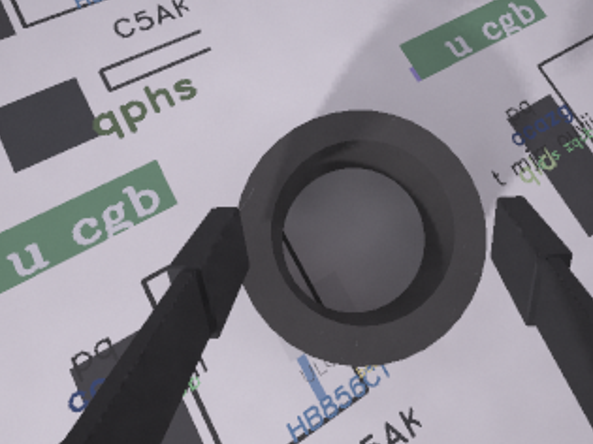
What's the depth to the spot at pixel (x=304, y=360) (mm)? 197 mm
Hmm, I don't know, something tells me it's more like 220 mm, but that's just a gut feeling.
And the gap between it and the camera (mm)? 197 mm
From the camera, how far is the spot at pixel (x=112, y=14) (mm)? 226 mm
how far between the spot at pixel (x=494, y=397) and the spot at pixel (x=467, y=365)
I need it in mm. 20 mm
